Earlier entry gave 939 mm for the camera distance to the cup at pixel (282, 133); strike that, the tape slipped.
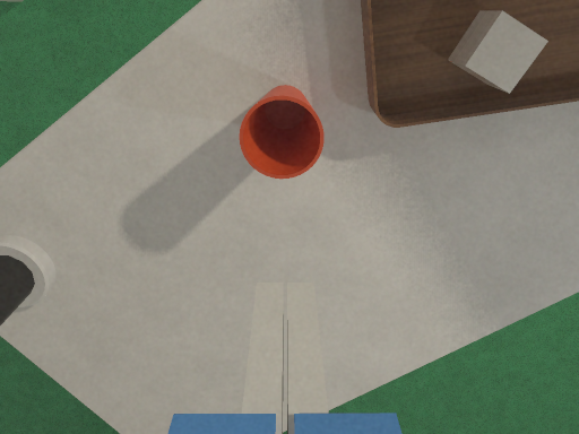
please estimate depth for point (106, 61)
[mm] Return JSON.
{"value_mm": 1147}
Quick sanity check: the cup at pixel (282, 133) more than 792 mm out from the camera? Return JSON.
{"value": false}
